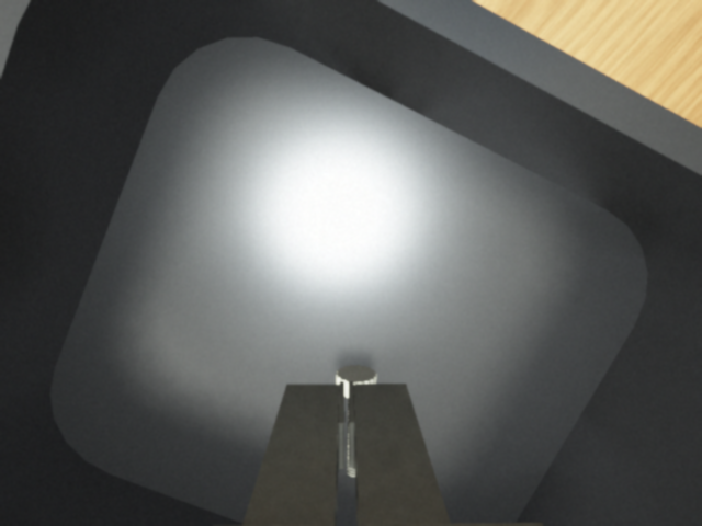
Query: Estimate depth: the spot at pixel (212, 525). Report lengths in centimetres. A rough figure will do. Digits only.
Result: 16
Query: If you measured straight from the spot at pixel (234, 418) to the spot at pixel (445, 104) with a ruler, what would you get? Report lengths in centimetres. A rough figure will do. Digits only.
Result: 13
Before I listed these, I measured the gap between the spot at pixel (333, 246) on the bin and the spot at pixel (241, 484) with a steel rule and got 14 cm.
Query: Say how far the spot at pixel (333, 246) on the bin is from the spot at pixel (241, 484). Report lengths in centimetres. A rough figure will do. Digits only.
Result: 14
